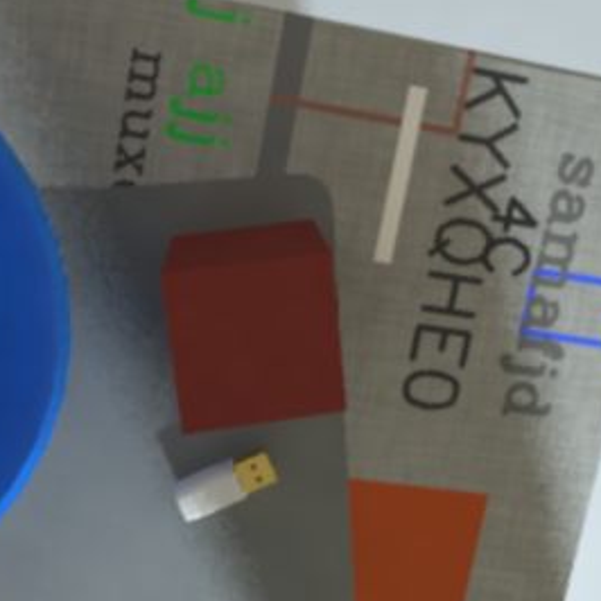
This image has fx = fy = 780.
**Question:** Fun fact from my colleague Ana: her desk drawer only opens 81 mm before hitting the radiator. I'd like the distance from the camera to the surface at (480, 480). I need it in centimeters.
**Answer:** 30.4 centimetres

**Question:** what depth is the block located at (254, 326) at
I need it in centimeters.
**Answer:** 22.5 centimetres

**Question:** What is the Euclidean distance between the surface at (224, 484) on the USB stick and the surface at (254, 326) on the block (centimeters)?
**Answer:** 8 centimetres

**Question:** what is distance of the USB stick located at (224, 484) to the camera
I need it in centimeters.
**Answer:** 28.1 centimetres

